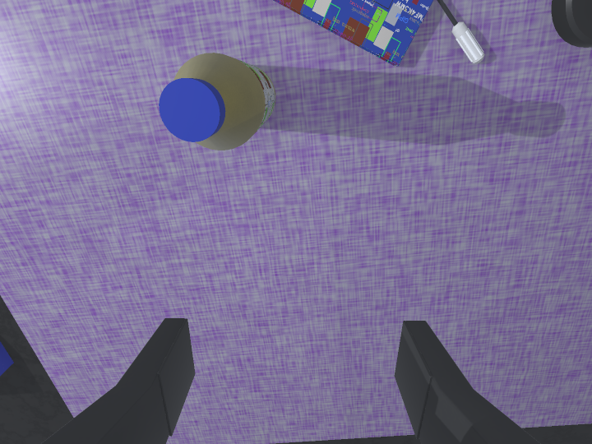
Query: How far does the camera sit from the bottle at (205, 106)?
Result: 15.5 centimetres.
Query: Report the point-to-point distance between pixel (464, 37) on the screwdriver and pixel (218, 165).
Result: 27.3 centimetres.
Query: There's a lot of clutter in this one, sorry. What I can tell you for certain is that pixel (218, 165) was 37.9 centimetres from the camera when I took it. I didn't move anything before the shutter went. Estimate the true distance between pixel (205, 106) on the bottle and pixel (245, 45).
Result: 20.3 centimetres.
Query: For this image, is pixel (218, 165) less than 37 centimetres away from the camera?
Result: No.
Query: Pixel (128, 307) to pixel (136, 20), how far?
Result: 37.3 centimetres.
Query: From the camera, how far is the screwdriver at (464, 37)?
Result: 31.2 centimetres.
